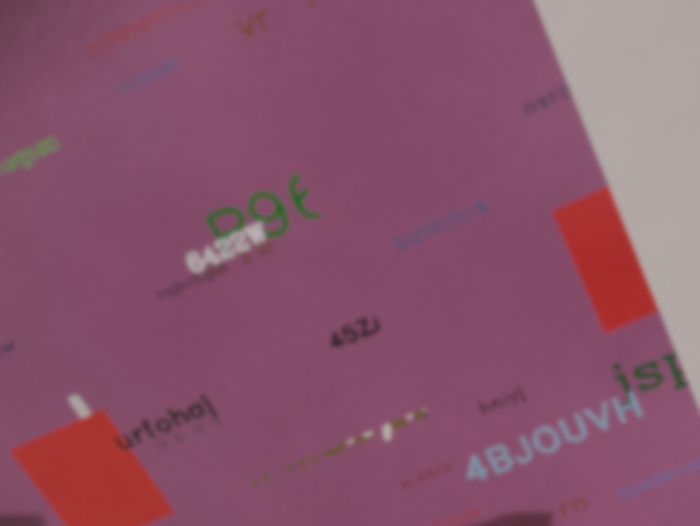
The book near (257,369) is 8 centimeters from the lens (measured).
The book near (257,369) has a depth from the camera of 8 centimeters.
